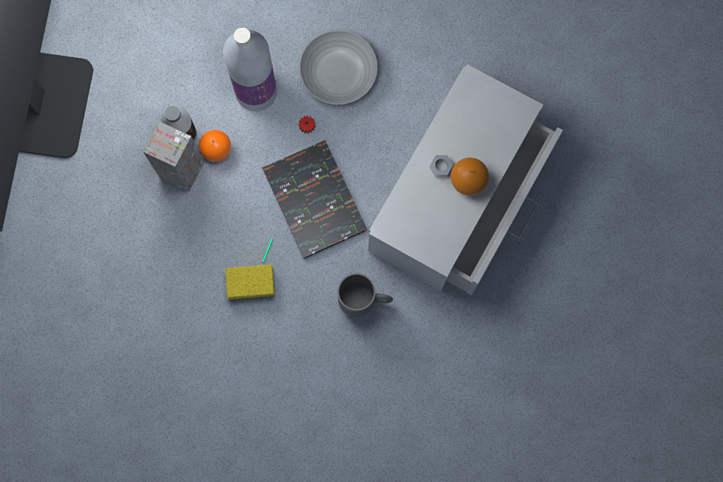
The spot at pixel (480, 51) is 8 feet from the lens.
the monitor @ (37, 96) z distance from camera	7.7 feet
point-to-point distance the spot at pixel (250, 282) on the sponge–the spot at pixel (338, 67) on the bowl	1.6 feet
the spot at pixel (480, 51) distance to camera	8 feet
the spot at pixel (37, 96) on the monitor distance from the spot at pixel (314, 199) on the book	2 feet
